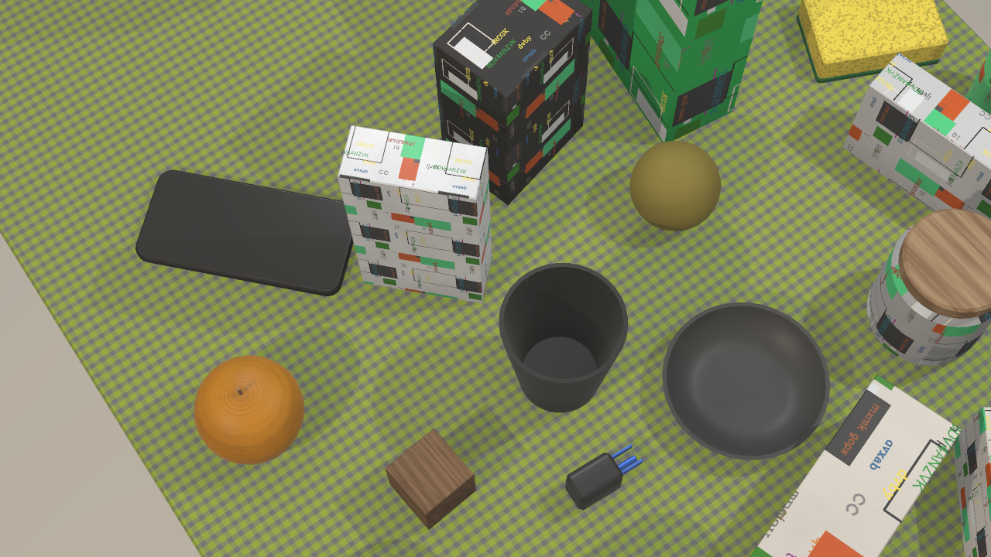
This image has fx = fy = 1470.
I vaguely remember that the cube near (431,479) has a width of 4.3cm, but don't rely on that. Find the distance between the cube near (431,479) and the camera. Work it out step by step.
Real size ≈ 4.7 cm
Edges: (404, 501), (458, 456)
Size in the image = √((458 − 404)² + (501 − 456)²) = 70 px
Distance from the camera = focal length × real size ÷ size in the image = 1470 × 4.7 ÷ 70 = 98.7 cm
